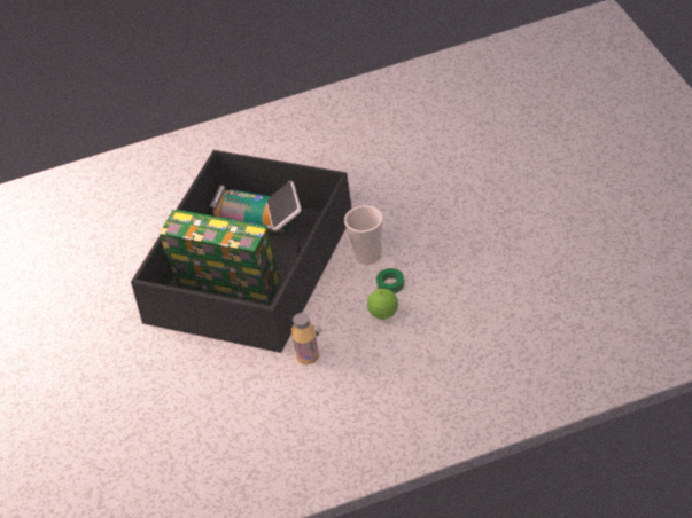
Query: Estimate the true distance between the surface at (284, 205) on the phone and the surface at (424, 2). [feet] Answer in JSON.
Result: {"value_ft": 7.2}
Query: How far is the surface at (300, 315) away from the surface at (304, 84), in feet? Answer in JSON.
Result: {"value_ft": 6.8}
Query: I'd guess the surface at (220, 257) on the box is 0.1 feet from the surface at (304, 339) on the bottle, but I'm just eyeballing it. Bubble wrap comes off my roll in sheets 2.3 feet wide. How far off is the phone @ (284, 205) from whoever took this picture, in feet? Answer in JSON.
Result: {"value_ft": 10.4}
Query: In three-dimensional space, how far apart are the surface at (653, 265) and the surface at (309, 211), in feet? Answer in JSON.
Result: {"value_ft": 2.4}
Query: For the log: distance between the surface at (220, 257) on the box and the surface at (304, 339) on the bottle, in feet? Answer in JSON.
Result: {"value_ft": 0.8}
